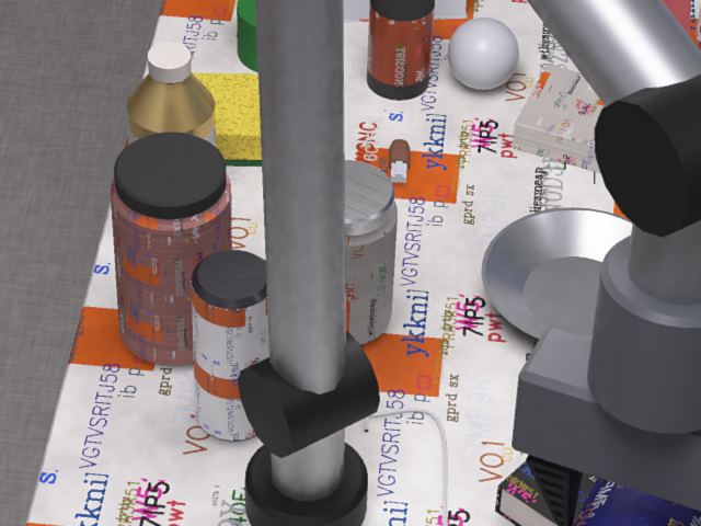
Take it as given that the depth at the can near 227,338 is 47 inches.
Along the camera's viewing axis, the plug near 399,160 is 56 inches out.
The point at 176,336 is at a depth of 50 inches.
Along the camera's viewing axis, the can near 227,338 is 47 inches out.
